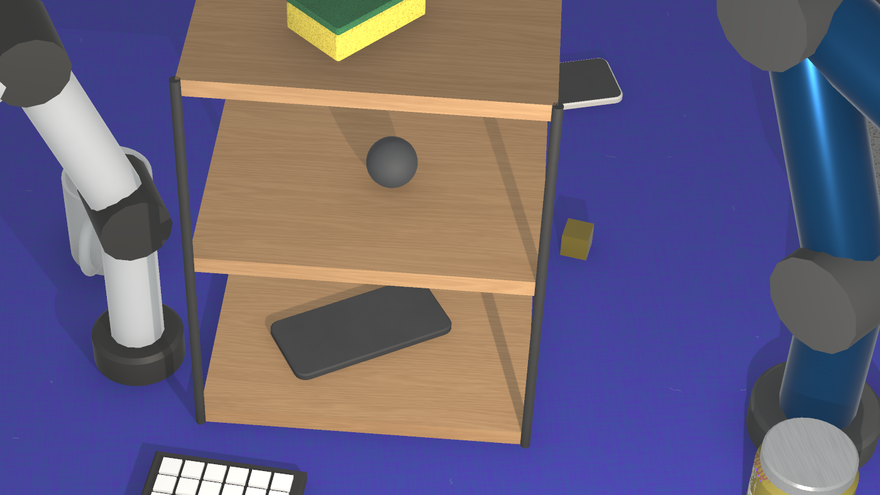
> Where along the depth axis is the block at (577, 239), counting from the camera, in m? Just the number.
1.83
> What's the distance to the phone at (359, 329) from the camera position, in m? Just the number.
1.73
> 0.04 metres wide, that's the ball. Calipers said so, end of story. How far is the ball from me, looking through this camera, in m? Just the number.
1.51
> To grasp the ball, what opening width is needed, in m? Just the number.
0.04
